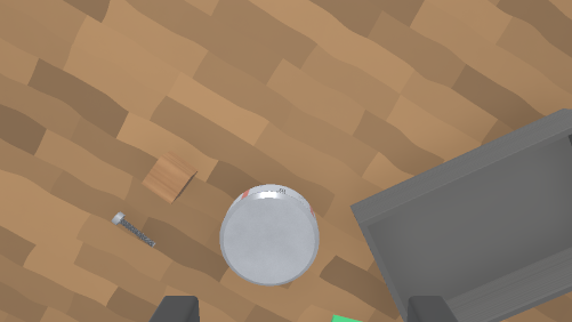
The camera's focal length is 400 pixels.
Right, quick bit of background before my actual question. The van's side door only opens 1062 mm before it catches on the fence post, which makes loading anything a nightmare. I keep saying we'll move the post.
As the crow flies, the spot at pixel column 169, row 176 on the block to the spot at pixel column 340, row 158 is 148 mm.
